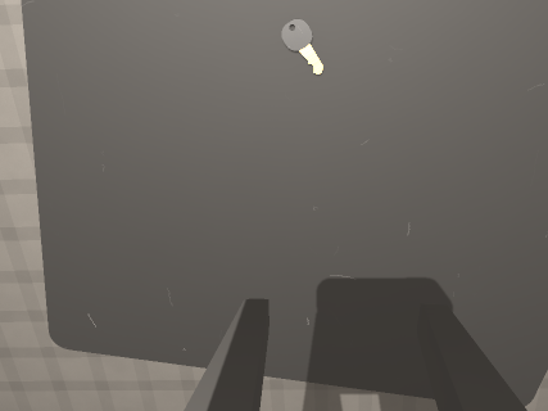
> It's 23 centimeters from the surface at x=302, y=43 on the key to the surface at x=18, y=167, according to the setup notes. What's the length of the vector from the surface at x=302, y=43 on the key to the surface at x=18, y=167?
23 centimeters
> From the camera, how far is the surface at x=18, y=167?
34 centimeters
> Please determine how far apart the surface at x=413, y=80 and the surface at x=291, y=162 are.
10 centimeters
